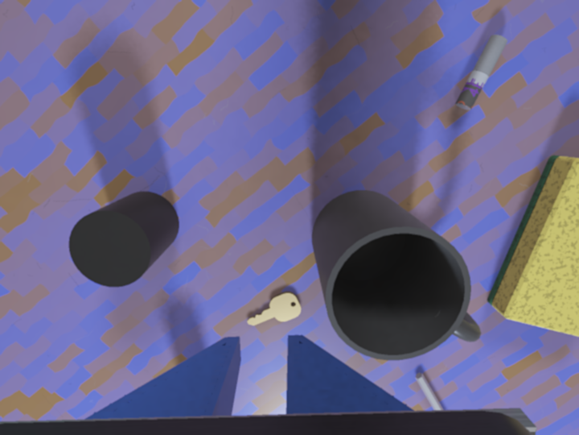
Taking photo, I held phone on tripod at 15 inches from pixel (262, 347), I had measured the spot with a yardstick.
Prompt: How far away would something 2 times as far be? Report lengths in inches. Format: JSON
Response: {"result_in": 30}

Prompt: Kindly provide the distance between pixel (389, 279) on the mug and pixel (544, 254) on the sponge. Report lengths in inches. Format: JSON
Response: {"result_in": 5.3}

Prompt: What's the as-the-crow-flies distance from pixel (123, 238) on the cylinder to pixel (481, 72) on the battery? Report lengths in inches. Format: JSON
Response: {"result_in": 12.3}

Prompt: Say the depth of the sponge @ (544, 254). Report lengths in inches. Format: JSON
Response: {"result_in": 12.7}

